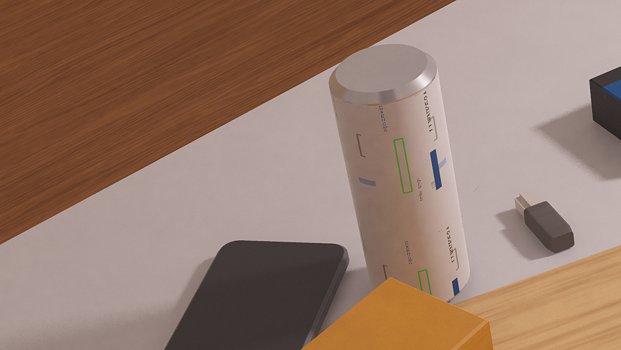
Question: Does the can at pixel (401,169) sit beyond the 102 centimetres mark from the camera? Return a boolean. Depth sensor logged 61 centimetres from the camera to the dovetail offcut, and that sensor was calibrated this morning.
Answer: False

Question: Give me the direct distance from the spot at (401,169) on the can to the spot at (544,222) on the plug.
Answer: 12 centimetres

